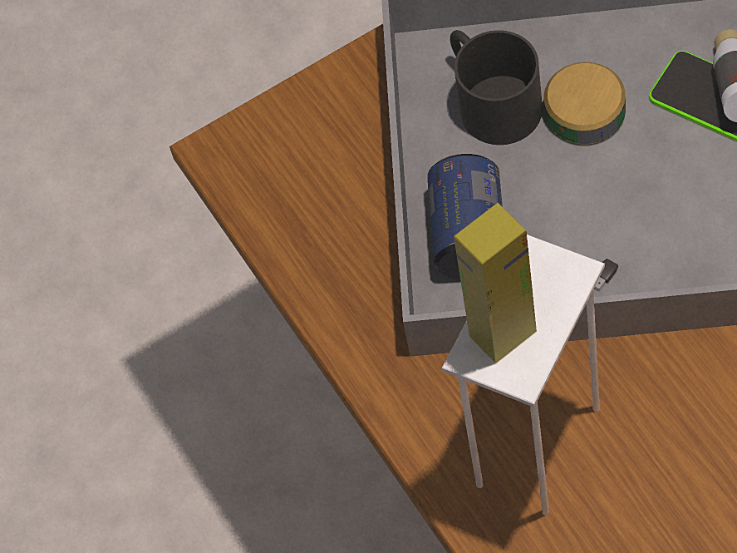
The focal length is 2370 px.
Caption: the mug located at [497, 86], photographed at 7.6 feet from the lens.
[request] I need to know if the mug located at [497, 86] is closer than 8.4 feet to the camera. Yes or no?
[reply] yes
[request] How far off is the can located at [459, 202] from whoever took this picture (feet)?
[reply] That's 7.2 feet.
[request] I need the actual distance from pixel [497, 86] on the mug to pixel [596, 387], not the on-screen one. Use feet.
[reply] I get 1.2 feet.
